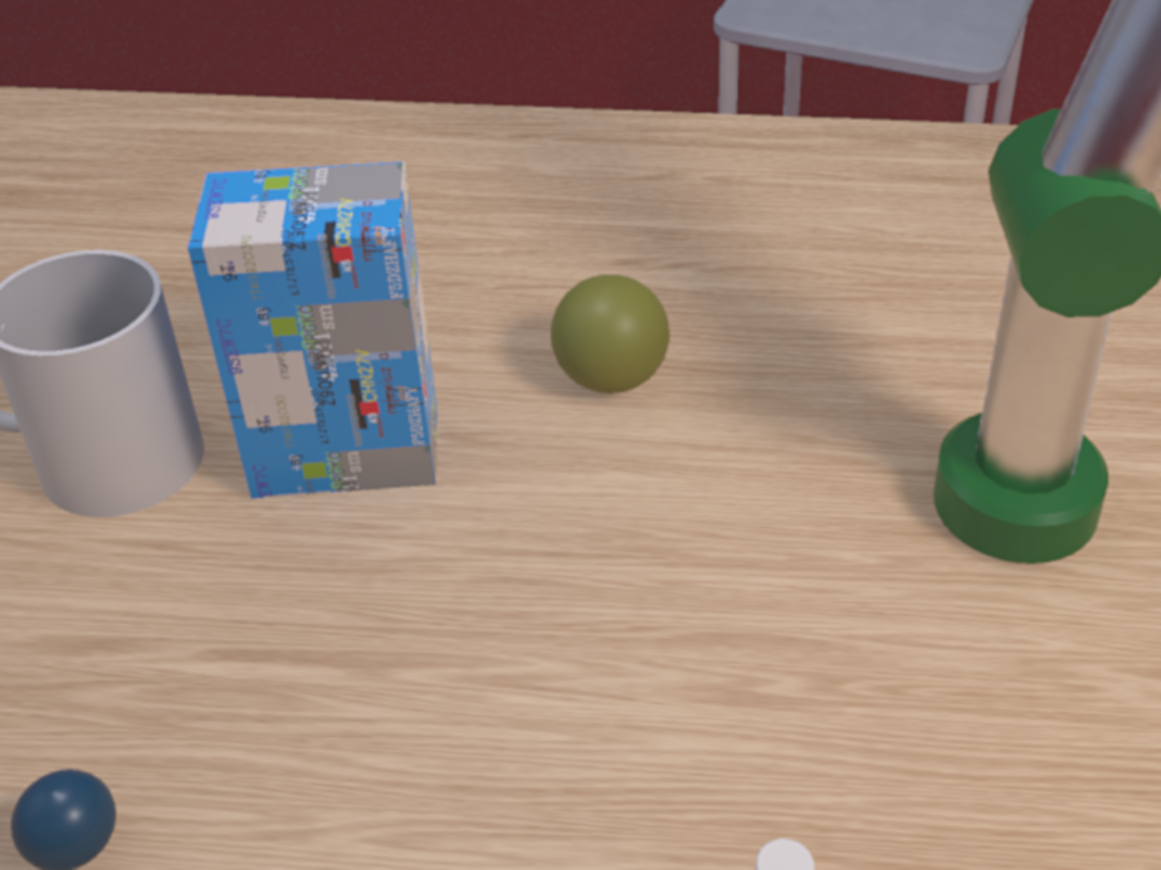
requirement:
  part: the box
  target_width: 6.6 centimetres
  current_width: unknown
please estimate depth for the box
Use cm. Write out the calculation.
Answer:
Physical span ≈ 10.0 cm
Edge pixels: (212, 343), (424, 315)
Span in the image = √((424 - 212)² + (343 - 315)²) = 214 px
Focal length ≈ 1470 px
Distance from the camera = focal length · physical span / span in the image = 1470 · 10.0 / 214 = 68.7 cm
